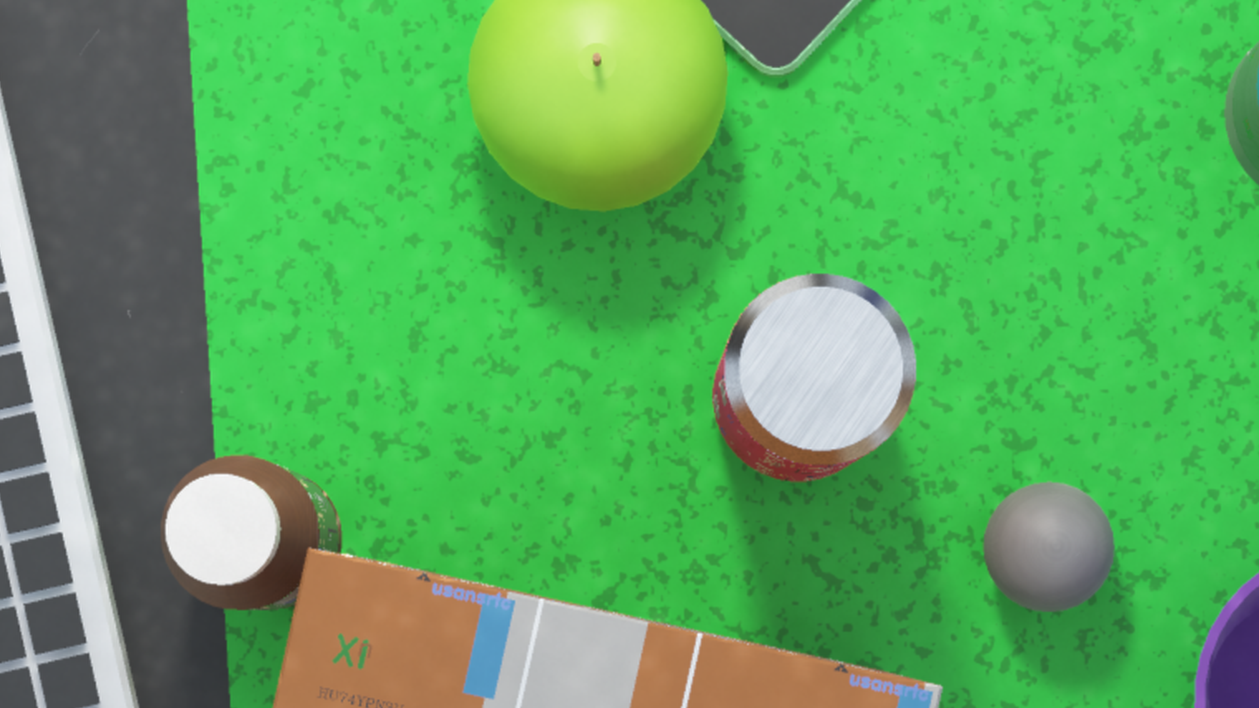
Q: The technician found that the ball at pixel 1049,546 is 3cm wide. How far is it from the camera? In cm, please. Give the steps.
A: Real size = 3.0 cm (from the question)
Edges: (1003, 501), (1094, 593)
Size in pixels = √((1094 - 1003)² + (593 - 501)²) = 129 px
Focal length ≈ 3560 px
Distance from the camera = focal length · real size / size in pixels = 3560 · 3.0 / 129 = 82.8 cm
